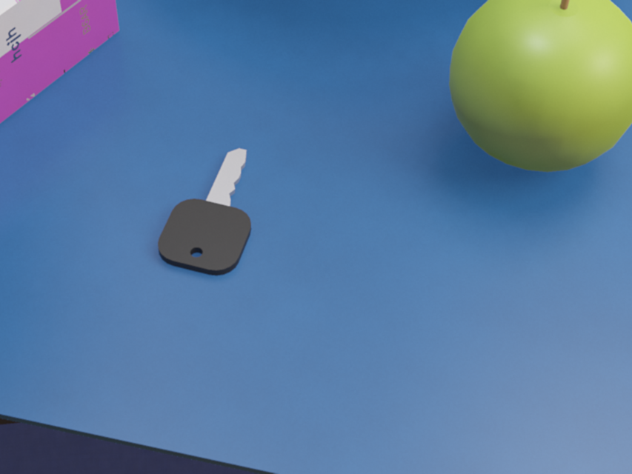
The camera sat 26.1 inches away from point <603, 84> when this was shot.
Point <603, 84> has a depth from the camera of 26.1 inches.
